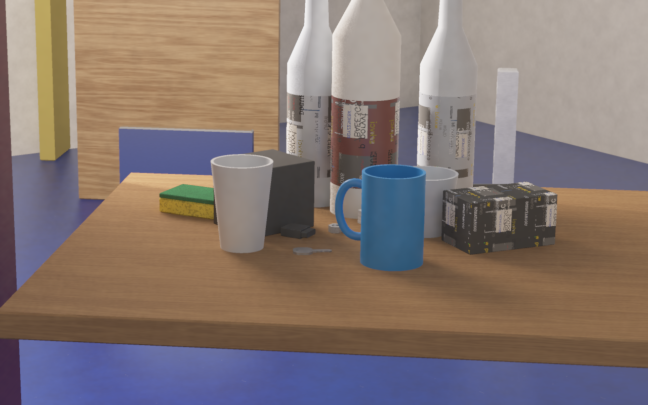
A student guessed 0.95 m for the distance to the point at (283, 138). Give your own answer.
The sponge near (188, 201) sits 1.88 m from the camera.
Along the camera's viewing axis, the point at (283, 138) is 5.42 m out.
